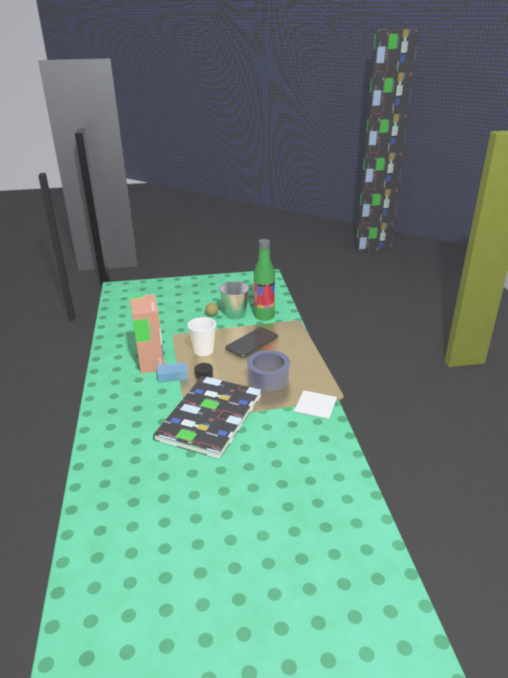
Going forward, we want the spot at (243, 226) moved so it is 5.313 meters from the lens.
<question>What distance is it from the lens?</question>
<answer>4.49 meters</answer>
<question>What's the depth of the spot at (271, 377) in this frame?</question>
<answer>1.291 meters</answer>
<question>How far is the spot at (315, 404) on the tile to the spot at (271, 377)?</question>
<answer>0.12 meters</answer>
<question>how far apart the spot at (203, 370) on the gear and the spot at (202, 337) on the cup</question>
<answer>0.099 meters</answer>
